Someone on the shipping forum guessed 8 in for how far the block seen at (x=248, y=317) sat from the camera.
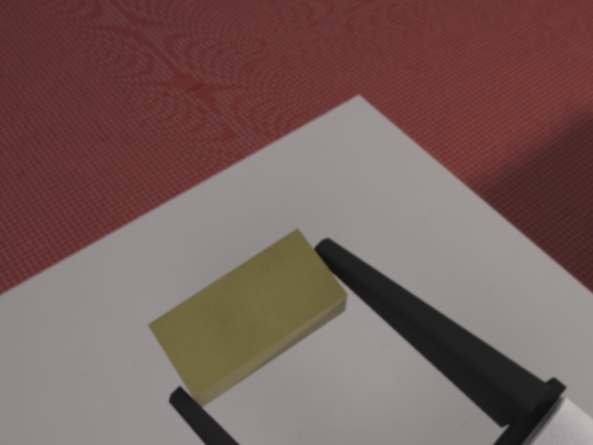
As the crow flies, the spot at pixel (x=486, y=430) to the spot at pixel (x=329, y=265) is 7 in.
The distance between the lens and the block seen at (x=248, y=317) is 11 in.
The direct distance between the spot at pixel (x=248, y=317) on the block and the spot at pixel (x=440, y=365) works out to 3 in.
